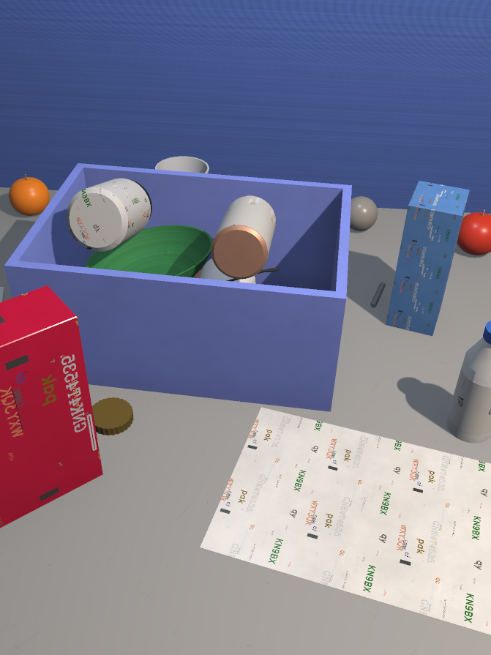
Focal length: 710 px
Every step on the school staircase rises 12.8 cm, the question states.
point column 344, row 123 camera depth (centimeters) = 145.4
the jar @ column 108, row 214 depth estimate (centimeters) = 84.2
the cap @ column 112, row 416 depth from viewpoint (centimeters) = 83.3
